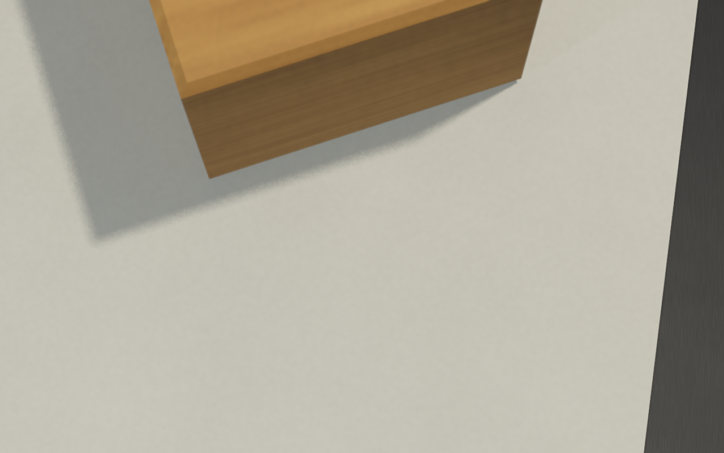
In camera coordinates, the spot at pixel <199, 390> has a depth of 24.7 centimetres.
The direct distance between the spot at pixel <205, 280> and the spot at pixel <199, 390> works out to 1.4 centimetres.
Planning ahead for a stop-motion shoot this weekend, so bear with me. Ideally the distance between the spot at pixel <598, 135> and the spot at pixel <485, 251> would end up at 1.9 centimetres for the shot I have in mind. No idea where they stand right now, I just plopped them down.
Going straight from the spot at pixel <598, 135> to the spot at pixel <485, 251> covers 2 centimetres.
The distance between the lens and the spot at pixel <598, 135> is 25.3 centimetres.
